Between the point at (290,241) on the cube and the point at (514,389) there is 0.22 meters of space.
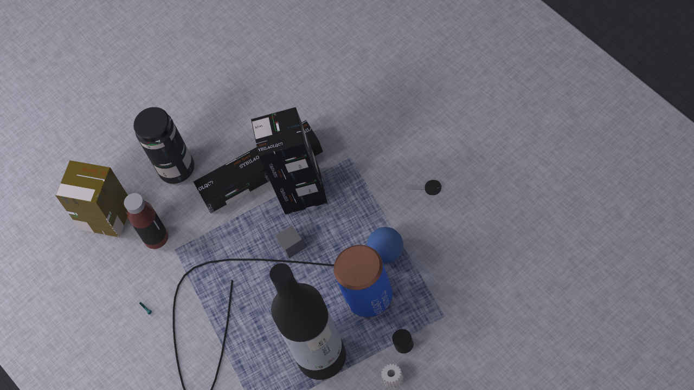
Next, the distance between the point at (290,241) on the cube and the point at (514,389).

0.22 meters.

